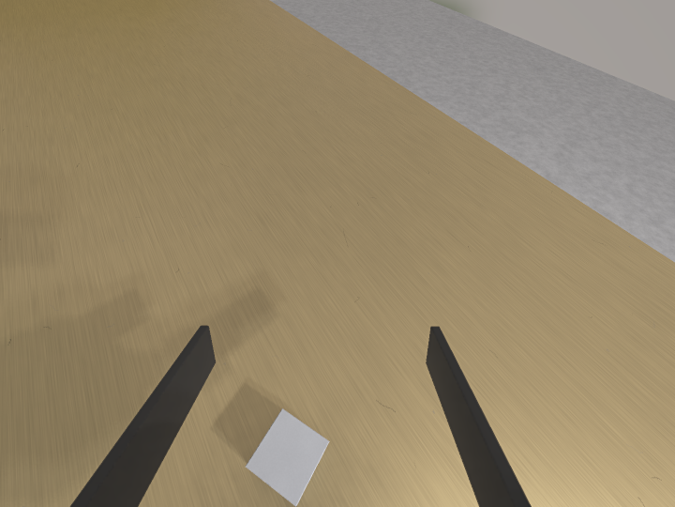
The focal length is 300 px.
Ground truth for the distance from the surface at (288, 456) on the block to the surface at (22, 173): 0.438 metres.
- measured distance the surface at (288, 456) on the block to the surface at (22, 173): 0.438 metres
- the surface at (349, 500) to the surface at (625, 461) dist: 0.208 metres
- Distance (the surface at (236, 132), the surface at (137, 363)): 0.336 metres
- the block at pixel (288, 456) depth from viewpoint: 0.177 metres
